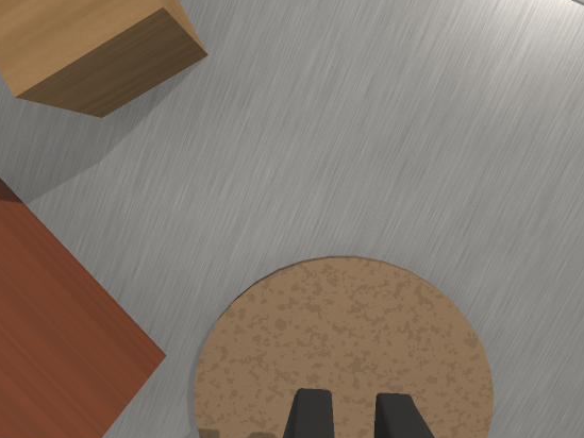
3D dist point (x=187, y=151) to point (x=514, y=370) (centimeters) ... 12.9
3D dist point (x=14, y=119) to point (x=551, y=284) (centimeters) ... 17.9
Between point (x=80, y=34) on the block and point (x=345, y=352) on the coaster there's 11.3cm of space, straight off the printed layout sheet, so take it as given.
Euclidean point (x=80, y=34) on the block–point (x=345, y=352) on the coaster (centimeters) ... 11.3
